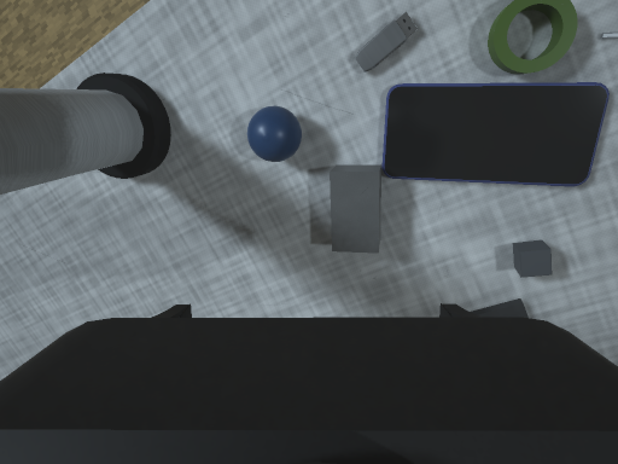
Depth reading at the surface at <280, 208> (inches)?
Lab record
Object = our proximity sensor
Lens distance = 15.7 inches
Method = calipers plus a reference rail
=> 13.5 inches.
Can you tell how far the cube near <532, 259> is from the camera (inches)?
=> 11.3 inches.
